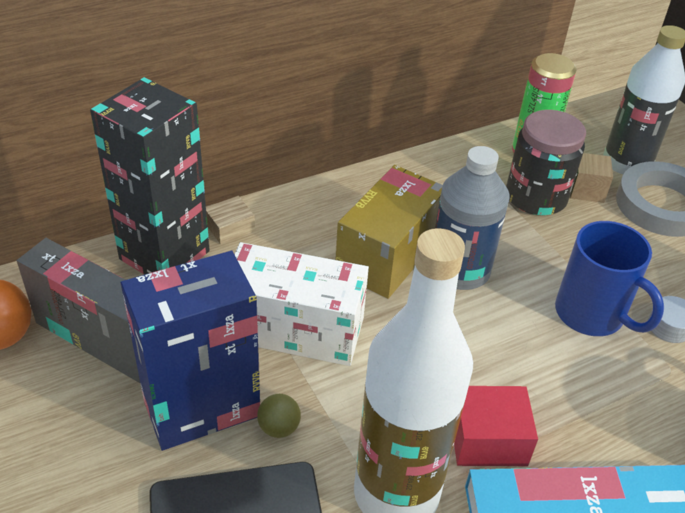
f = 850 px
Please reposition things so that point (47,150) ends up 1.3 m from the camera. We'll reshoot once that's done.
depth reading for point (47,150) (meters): 1.095
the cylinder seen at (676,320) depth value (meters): 0.877
